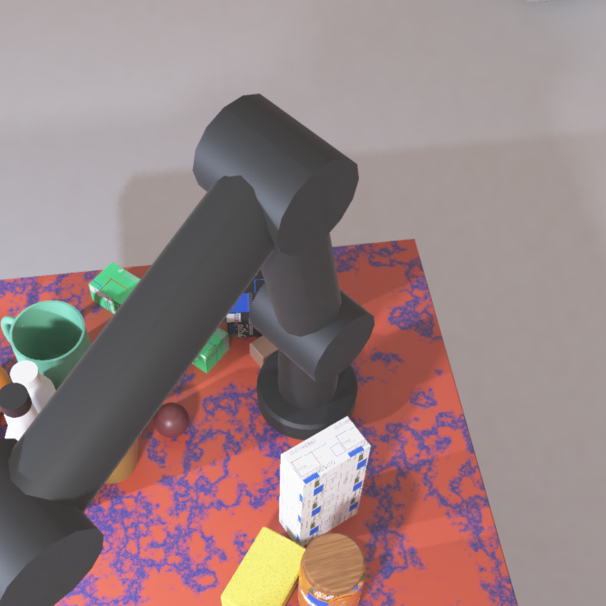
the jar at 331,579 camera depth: 0.902 m
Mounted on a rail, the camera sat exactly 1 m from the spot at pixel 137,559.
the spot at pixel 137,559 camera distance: 1 m
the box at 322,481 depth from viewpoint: 0.899 m
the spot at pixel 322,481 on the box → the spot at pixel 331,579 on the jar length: 0.094 m
